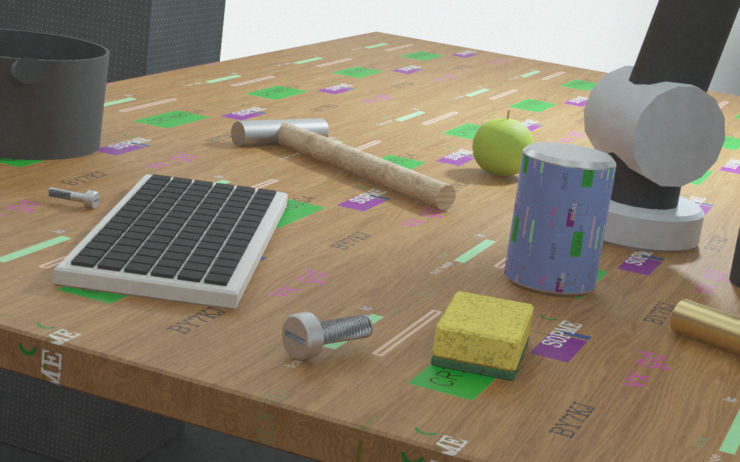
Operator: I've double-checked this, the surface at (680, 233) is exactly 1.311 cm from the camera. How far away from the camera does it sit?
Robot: I think there's been a mix-up: it looks like 1.311 m, not 1.311 cm.
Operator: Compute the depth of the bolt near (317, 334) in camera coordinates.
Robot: 0.925 m
